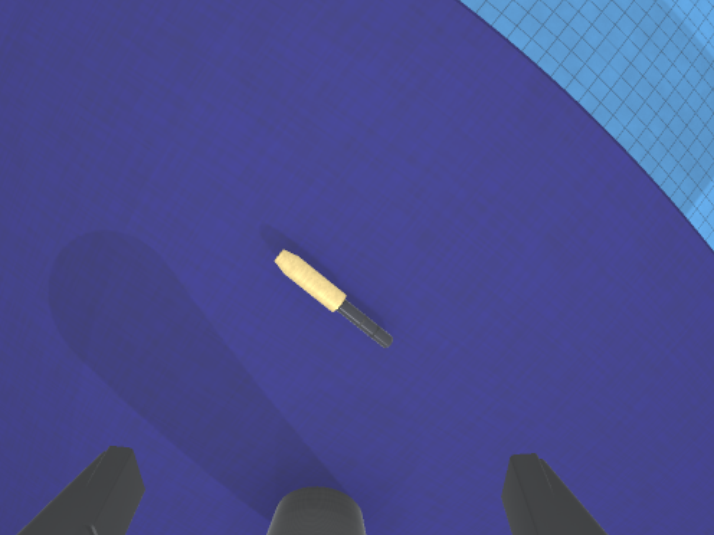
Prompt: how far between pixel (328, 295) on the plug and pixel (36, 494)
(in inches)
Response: ~9.7 in

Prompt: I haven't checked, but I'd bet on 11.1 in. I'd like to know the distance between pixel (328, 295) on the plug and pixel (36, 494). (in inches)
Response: ~9.7 in

